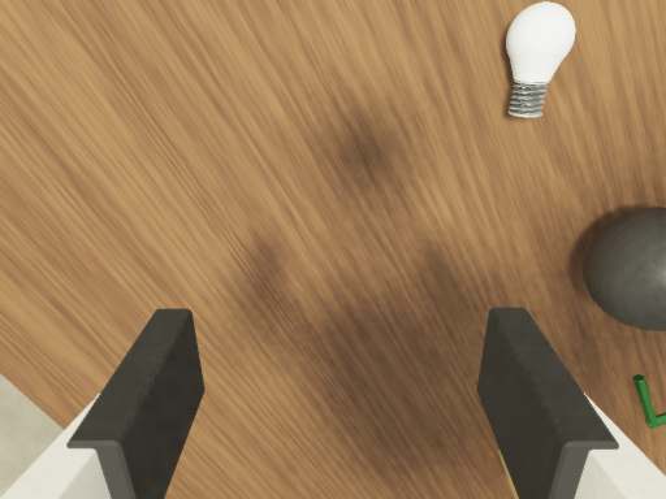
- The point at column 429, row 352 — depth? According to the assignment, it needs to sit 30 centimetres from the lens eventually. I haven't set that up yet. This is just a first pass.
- 27.1 centimetres, roughly.
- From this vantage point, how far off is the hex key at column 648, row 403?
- I'd say 28.1 centimetres.
